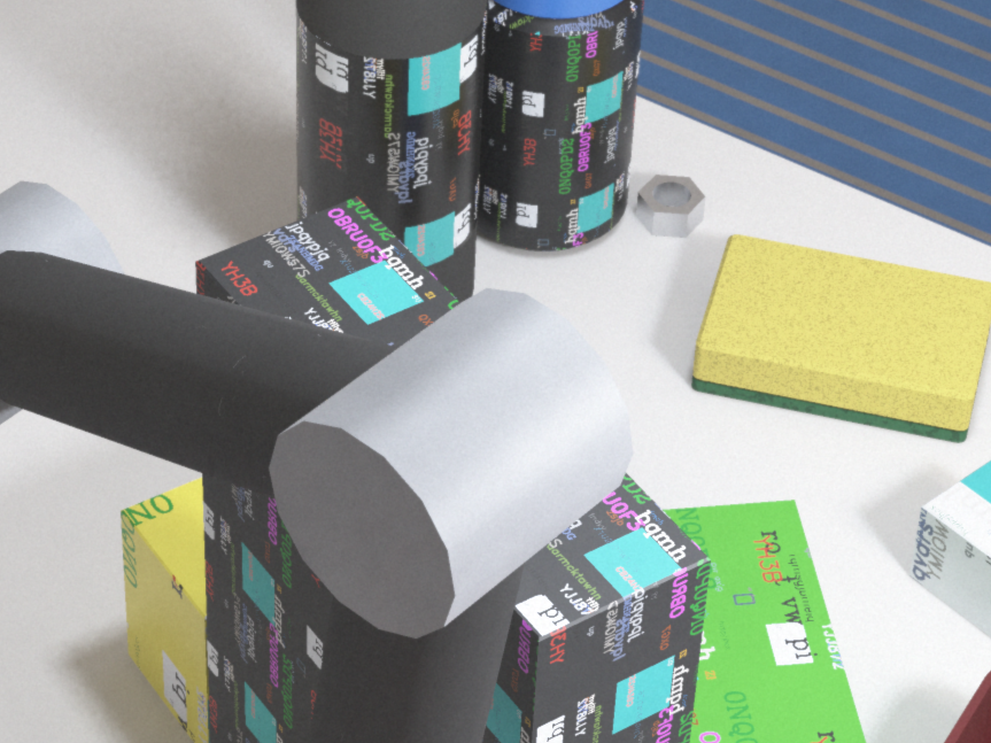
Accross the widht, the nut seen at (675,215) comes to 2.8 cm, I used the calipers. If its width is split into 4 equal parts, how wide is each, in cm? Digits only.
0.7
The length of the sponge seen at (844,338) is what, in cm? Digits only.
11.2
